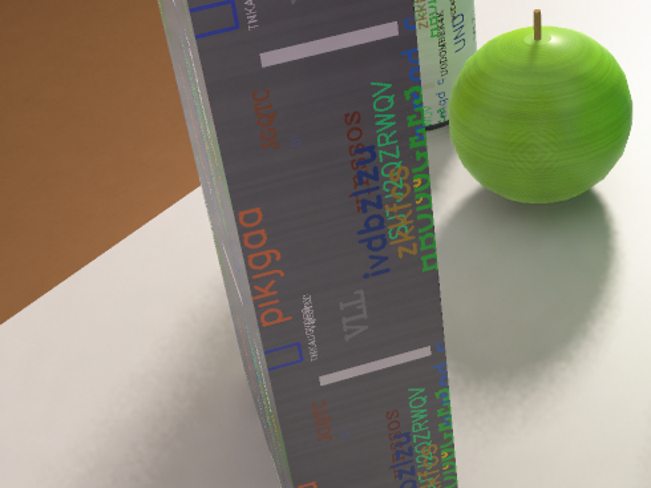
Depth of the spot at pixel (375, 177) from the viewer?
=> 21.2 cm
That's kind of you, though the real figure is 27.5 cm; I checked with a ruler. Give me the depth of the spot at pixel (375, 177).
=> 27.5 cm
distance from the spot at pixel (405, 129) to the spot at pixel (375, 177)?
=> 1.4 cm
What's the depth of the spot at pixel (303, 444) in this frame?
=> 31.8 cm
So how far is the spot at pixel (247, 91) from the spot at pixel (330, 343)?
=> 7.8 cm
